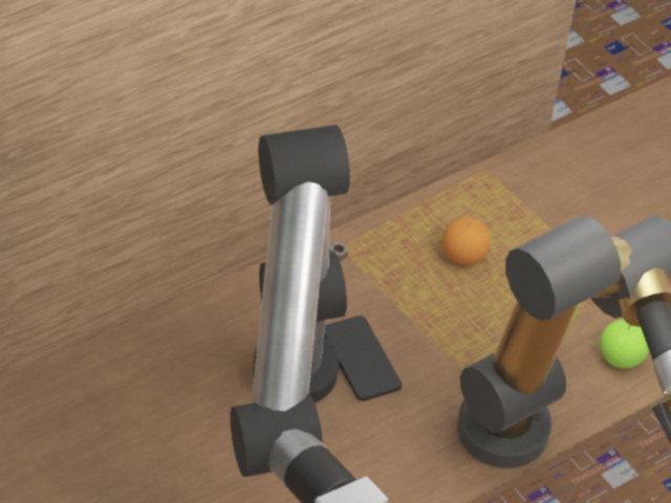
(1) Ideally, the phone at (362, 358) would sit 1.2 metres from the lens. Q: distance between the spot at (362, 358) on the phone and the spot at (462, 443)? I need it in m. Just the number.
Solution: 0.2
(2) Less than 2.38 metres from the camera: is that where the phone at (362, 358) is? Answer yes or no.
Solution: no
